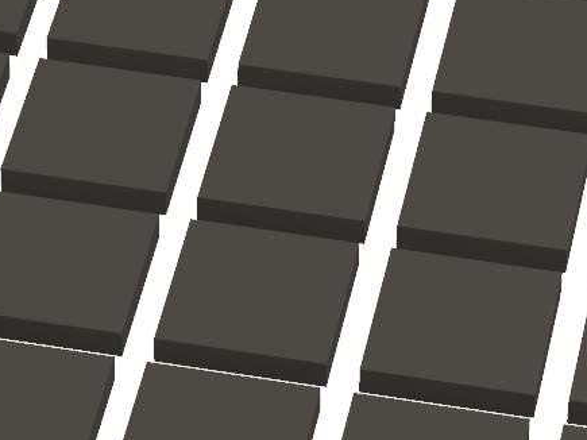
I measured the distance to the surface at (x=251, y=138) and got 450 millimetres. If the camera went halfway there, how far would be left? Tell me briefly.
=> Going by the figure you gave, it's 225 millimetres.
